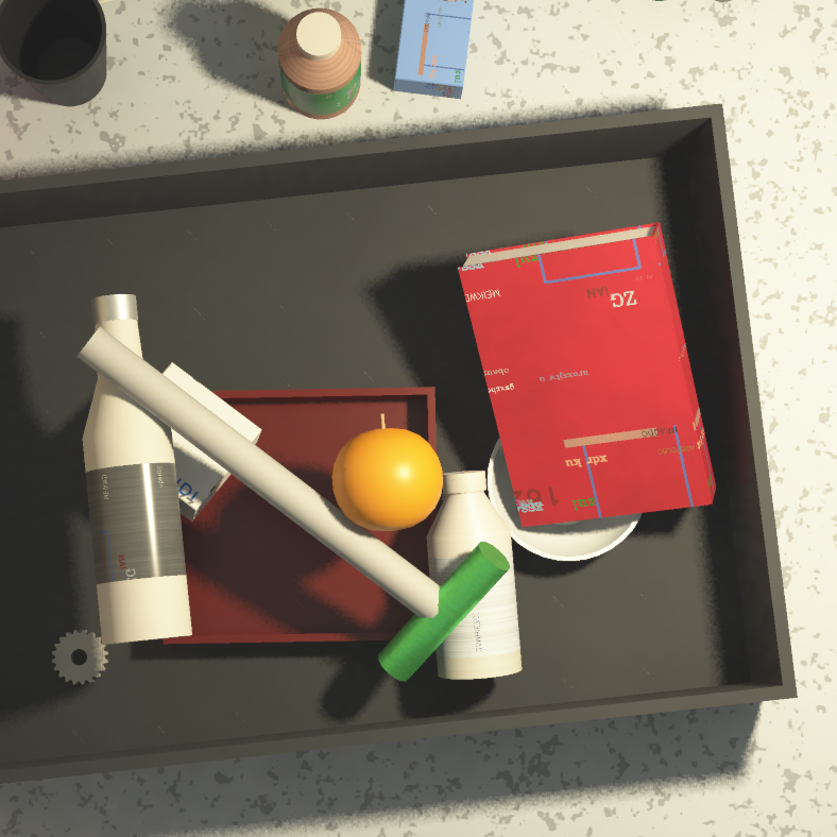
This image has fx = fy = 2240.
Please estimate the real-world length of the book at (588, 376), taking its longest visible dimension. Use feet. 0.7 ft.
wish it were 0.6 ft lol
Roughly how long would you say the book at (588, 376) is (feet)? 0.7 ft.
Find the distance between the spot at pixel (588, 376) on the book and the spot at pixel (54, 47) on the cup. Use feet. 1.5 ft.
